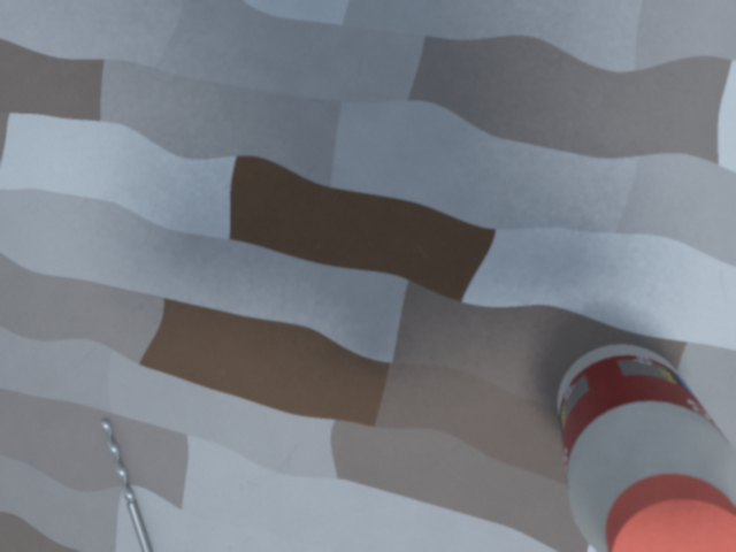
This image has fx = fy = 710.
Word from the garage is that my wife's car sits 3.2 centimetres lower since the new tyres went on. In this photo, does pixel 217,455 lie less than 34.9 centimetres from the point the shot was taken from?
Yes.
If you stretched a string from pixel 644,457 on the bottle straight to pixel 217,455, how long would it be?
17.9 centimetres.
